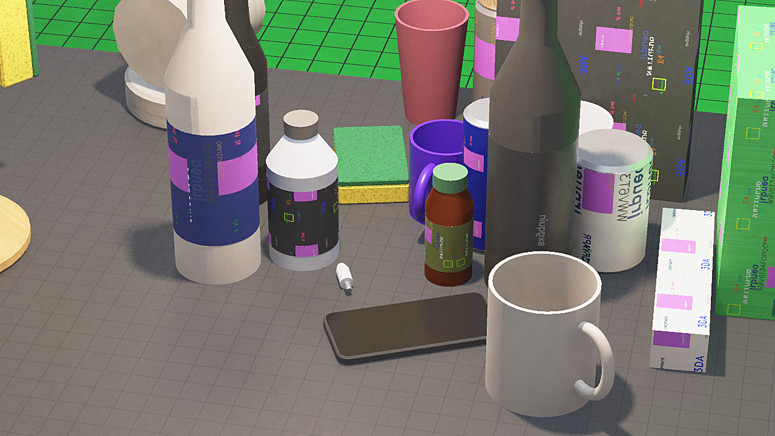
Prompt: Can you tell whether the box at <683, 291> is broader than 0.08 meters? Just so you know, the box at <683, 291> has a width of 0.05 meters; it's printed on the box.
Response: no

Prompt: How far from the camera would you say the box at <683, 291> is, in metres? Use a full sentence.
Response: The camera is separated from the box at <683, 291> by 1.86 meters.

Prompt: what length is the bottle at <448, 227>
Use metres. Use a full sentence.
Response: The overall length of the bottle at <448, 227> works out to 0.12 meters.

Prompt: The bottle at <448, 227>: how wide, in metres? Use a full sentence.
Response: Measured across, the bottle at <448, 227> comes to 0.04 meters.

